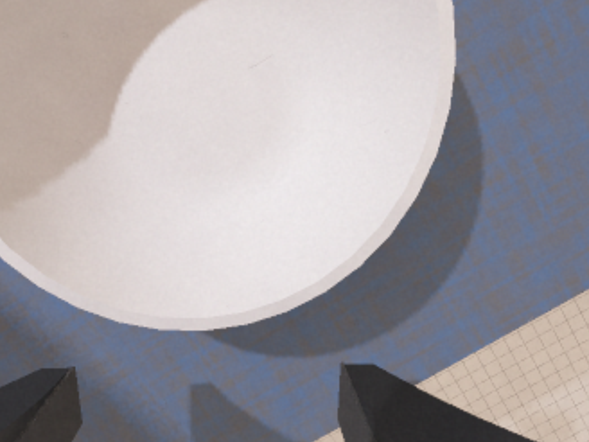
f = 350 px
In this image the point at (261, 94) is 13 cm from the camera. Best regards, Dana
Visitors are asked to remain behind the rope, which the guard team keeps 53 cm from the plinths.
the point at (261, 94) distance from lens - 13 cm
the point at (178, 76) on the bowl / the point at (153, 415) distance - 15 cm
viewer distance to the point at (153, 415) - 16 cm
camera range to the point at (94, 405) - 15 cm
